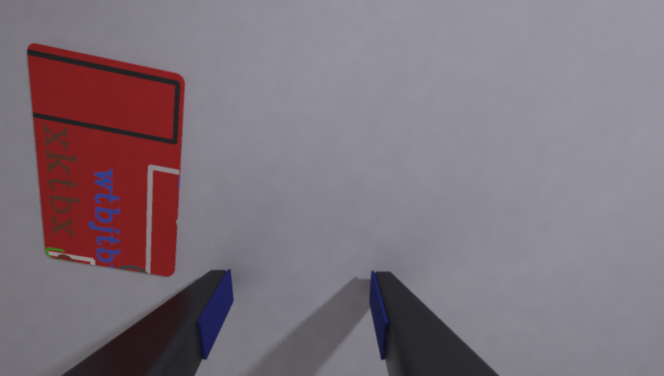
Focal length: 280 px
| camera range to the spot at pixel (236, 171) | 11.5 cm |
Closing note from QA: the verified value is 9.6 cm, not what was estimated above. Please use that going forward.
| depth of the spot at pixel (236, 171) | 9.6 cm |
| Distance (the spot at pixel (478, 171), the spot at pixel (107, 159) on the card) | 12.3 cm |
